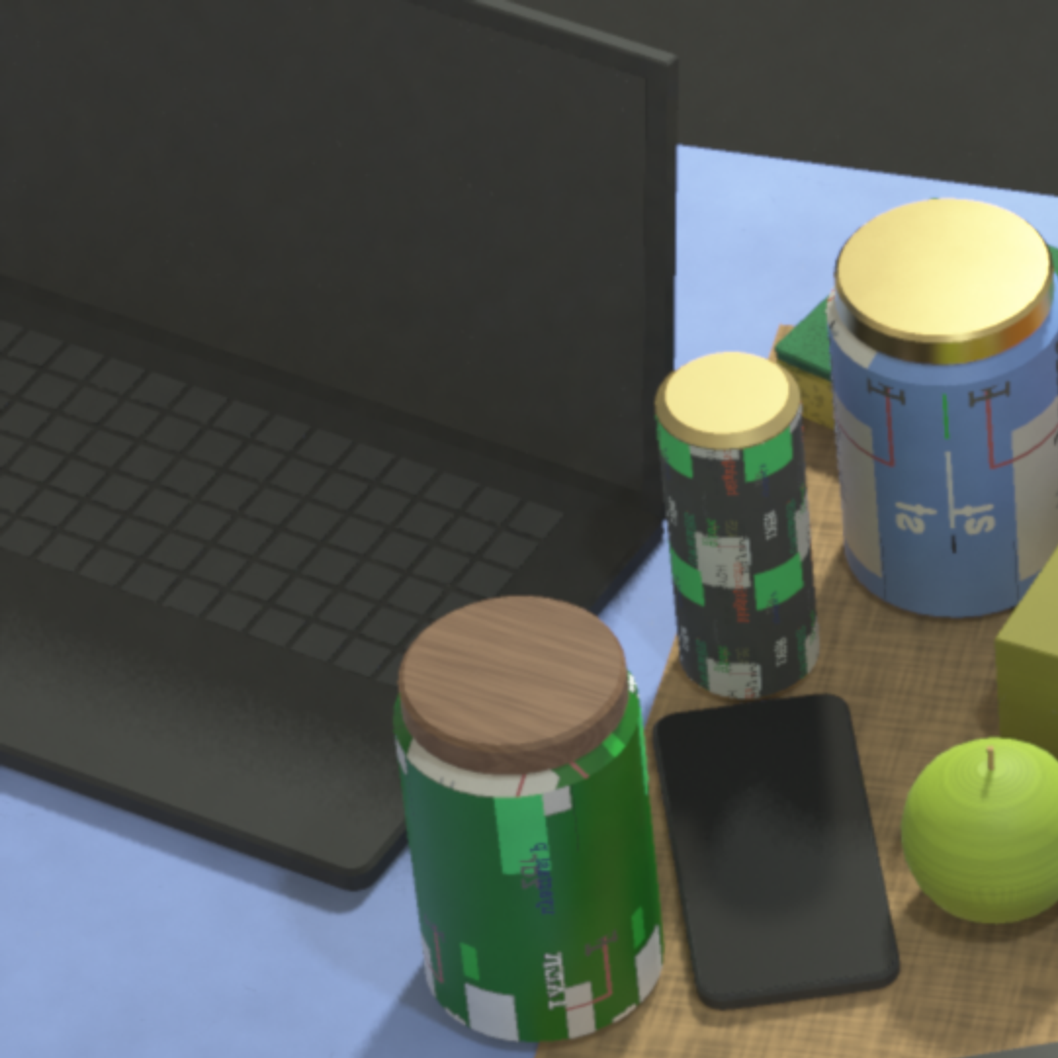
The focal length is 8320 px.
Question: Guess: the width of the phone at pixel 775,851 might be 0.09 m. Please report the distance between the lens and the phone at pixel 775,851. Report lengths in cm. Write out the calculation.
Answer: Real size ~ 7.4 cm
Opposite edges: (674, 869), (873, 834)
Size in pixels = sqrt((873 - 674)**2 + (869 - 834)**2) = 202 px
Distance from the camera = focal length * real size / size in pixels = 8320 * 7.4 / 202 = 304.8 cm
